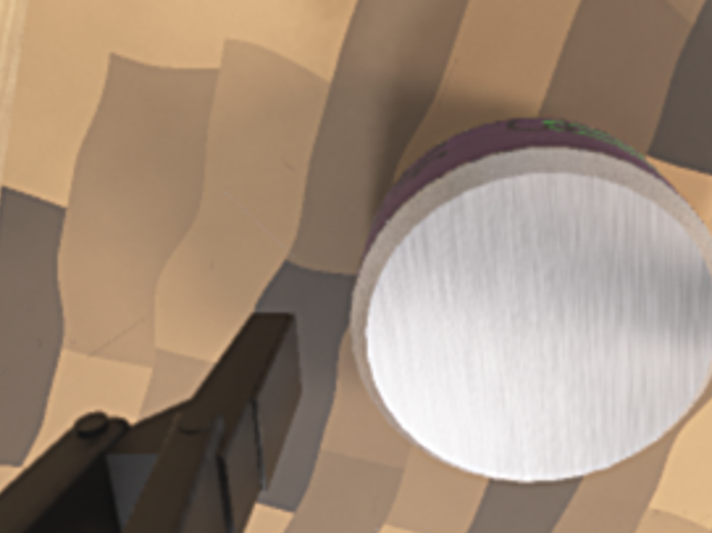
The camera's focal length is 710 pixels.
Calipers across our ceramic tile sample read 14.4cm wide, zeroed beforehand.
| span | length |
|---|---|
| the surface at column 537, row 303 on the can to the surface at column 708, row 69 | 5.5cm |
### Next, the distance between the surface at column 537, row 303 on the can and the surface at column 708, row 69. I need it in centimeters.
5.5cm.

